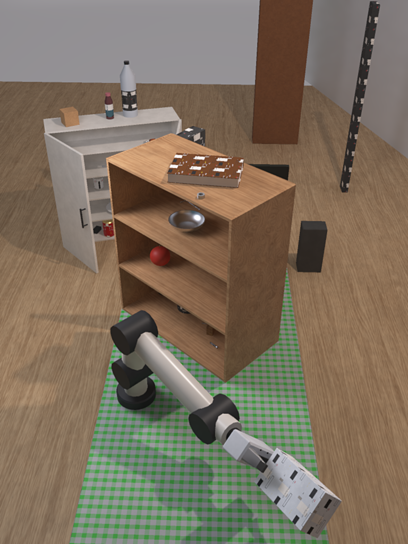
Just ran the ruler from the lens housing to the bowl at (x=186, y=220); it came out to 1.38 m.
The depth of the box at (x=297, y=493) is 0.94 m.
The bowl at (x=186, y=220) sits 1.38 m from the camera.
